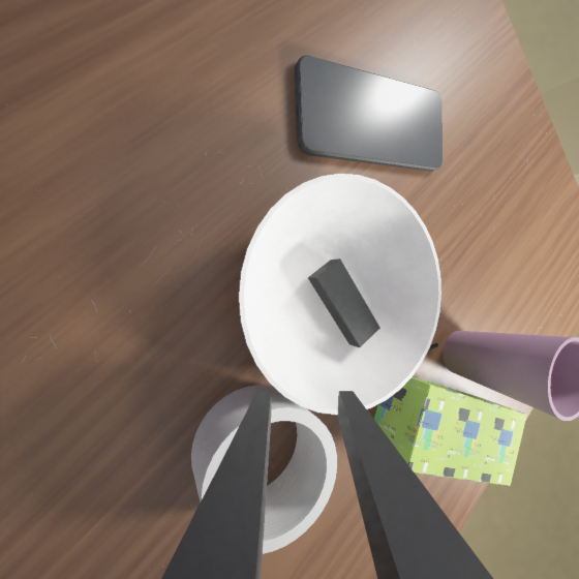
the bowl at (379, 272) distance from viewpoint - 11 in
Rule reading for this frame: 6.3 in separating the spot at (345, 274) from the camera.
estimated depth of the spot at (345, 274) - 6.3 in
